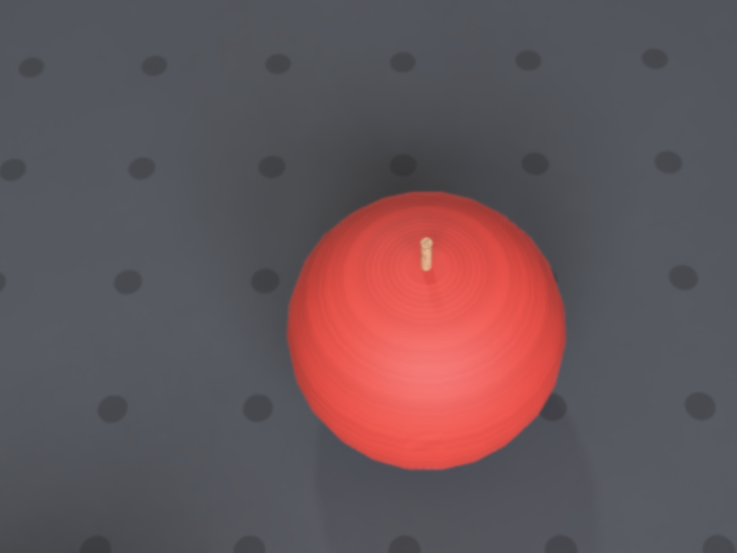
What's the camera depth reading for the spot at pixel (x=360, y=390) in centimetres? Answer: 28.5 cm
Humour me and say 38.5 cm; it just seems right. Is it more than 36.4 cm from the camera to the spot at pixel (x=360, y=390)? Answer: no
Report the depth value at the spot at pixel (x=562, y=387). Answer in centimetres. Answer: 33.8 cm
